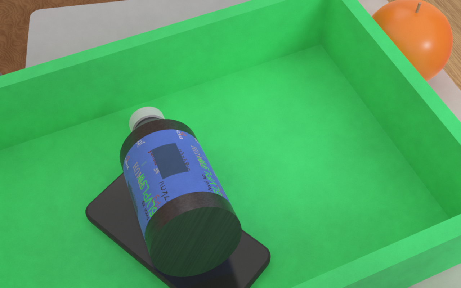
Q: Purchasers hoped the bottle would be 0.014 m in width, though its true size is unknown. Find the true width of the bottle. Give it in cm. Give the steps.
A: Distance ≈ 38.2 cm
Endpoints: (133, 203), (216, 175)
Span in the image = √((216 − 133)² + (203 − 175)²) = 88 px
Focal length ≈ 550 px
Actual span = distance × span in the image / focal length = 38.2 × 88 / 550 = 6.1 cm
